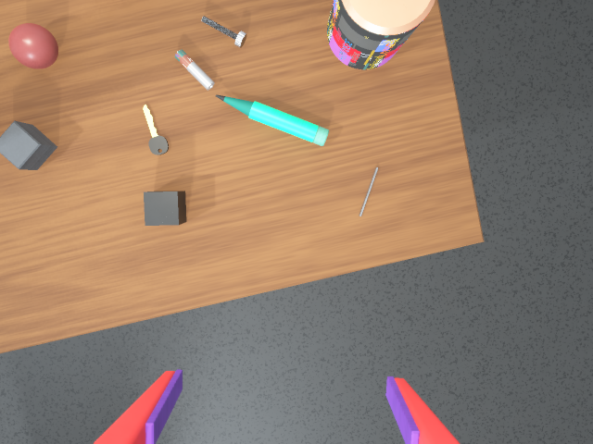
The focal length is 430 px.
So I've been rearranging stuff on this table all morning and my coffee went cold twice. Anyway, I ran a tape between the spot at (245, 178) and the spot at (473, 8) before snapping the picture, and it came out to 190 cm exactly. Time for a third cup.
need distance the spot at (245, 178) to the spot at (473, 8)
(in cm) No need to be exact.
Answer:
190
